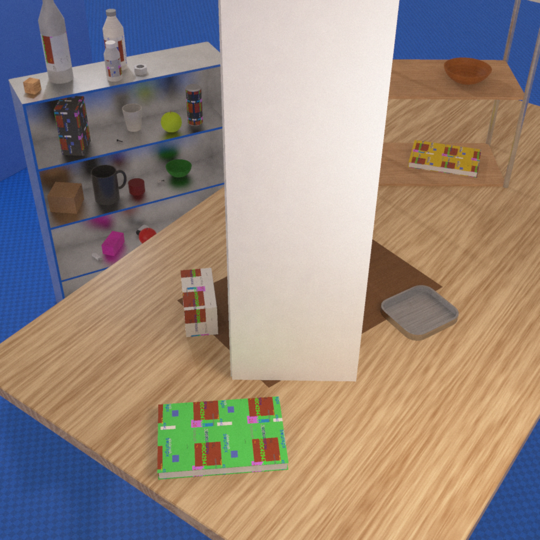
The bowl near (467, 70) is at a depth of 192.9 cm.
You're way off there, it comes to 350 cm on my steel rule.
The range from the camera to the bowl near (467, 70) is 350 cm.
